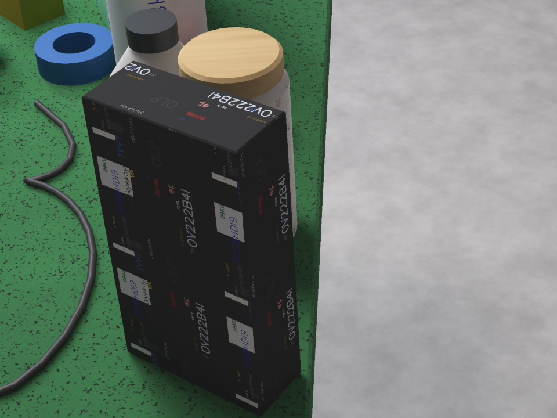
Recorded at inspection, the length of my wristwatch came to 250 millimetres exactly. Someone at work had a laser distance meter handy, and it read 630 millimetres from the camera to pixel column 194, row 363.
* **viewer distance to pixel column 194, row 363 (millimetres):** 630
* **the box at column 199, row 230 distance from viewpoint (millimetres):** 564
